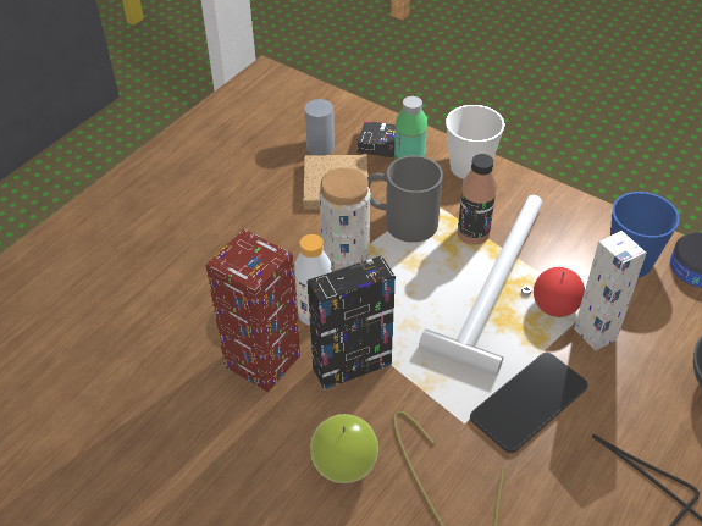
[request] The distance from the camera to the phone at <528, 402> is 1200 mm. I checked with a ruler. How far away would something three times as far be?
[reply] 3600 mm
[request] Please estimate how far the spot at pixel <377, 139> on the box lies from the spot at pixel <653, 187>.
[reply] 1581 mm
